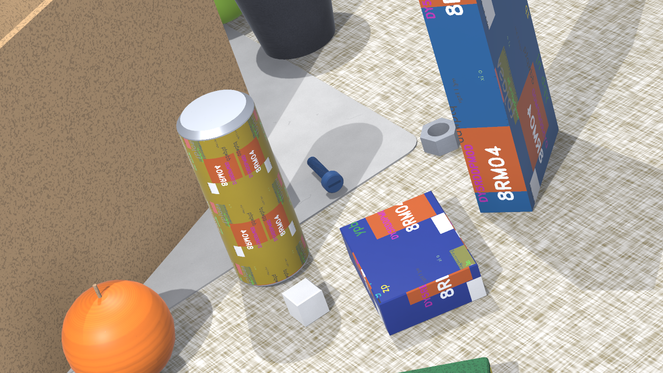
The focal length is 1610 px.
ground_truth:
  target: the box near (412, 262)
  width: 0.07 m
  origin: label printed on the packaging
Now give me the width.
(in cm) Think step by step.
True span ≈ 7.0 cm (given)
No estimate is needed, so the answer is 7.0 cm.
